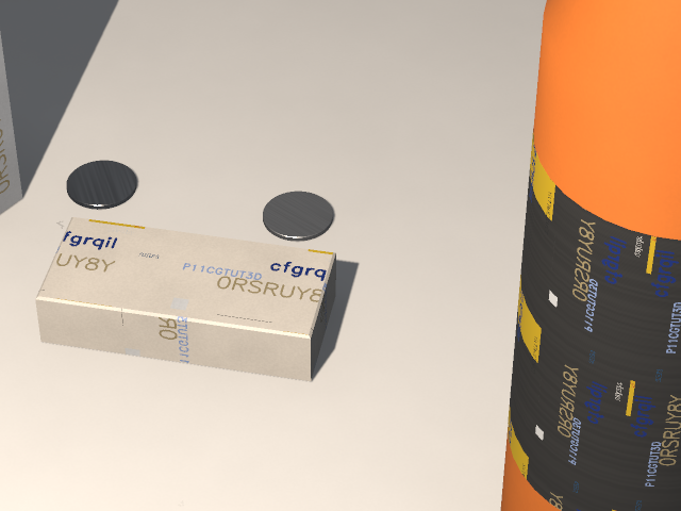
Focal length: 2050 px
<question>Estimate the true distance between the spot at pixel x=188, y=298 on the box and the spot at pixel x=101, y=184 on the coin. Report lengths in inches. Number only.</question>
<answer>3.5</answer>
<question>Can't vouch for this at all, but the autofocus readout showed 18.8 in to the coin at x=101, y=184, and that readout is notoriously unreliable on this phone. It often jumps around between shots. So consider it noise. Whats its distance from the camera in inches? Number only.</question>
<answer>28.9</answer>
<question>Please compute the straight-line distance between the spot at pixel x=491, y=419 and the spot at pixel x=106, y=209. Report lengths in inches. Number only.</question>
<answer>6.5</answer>
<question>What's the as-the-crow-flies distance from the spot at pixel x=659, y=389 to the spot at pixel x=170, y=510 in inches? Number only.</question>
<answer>6.7</answer>
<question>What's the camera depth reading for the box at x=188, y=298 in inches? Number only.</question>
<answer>26.1</answer>
